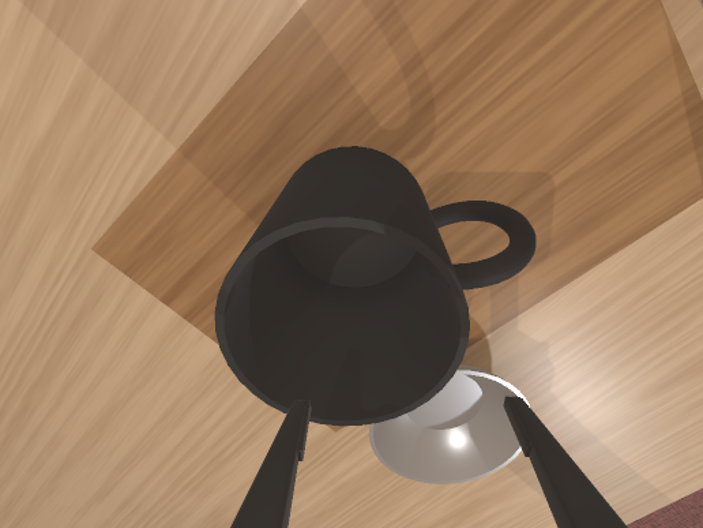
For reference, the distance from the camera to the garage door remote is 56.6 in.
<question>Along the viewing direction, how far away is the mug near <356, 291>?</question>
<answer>About 9.6 in</answer>
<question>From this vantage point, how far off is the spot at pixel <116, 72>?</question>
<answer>About 8.1 in</answer>
